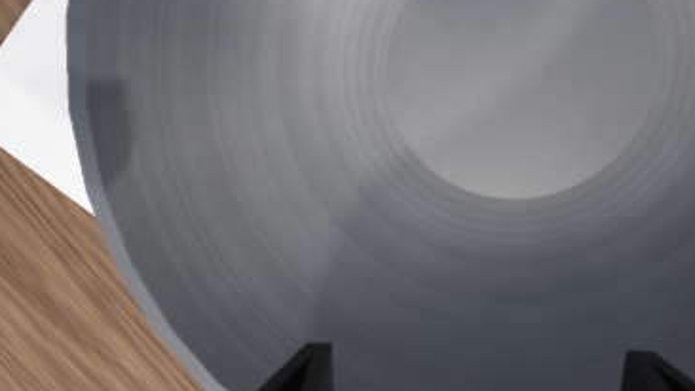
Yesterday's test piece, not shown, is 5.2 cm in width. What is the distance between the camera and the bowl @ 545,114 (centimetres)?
14.5
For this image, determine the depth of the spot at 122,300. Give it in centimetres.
18.2
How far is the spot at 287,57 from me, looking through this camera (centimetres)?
13.7
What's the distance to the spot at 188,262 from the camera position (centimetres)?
12.3
